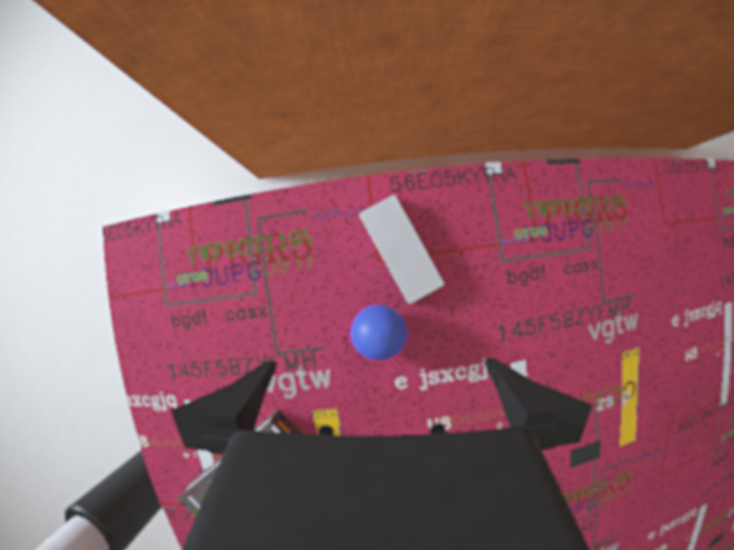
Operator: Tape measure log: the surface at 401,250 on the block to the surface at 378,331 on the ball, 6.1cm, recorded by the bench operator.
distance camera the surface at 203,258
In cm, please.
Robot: That's 28.2cm.
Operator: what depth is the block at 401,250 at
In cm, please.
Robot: The camera is 26.3cm from the block at 401,250.
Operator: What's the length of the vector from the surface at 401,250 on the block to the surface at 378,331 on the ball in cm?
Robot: Straight line: 6.1cm.
